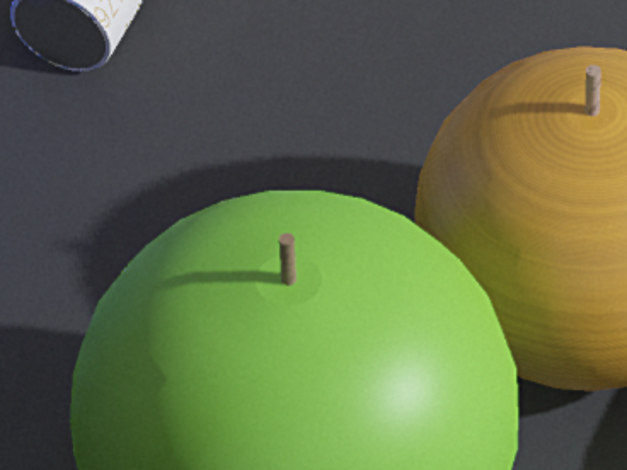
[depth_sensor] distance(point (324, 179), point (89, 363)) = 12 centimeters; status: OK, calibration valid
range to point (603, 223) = 78.9 centimeters
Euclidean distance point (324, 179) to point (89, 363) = 12 centimeters
